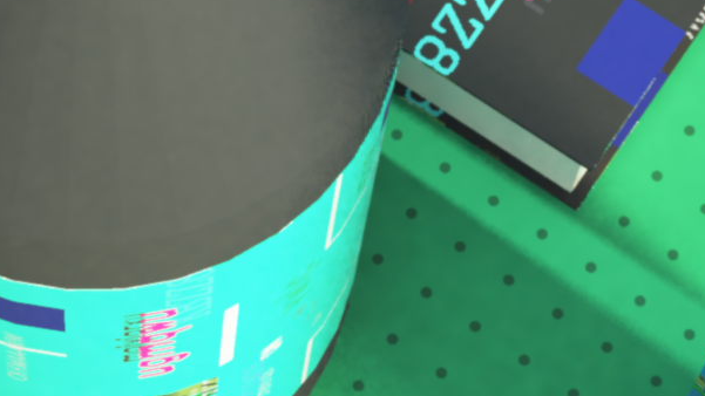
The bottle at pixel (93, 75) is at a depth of 434 millimeters.
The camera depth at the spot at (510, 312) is 580 millimeters.
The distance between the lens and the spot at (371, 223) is 583 millimeters.
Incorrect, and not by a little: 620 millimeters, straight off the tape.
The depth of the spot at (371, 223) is 620 millimeters.
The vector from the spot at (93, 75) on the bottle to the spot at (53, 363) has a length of 76 millimeters.
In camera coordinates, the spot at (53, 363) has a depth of 530 millimeters.
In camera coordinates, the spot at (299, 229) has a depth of 507 millimeters.
